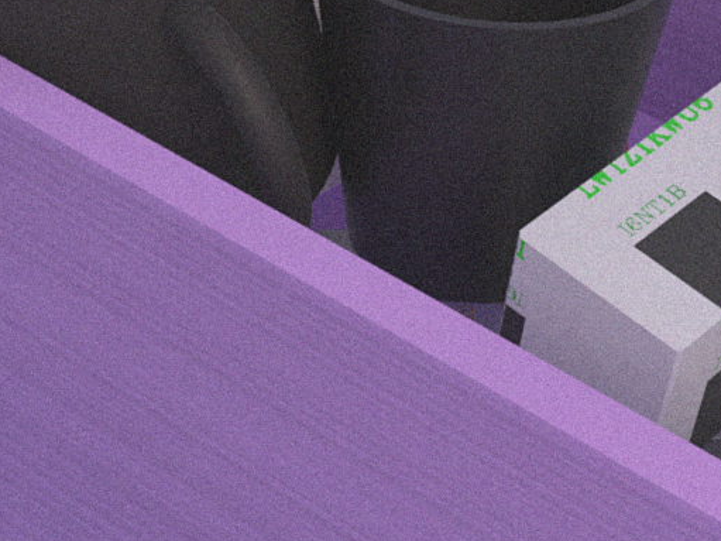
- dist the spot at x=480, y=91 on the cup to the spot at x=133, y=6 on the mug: 3 inches
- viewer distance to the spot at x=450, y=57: 22.5 inches
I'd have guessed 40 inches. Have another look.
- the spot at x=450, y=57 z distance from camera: 22.5 inches
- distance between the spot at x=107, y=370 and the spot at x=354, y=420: 3 inches
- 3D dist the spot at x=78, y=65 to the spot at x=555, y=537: 6.2 inches
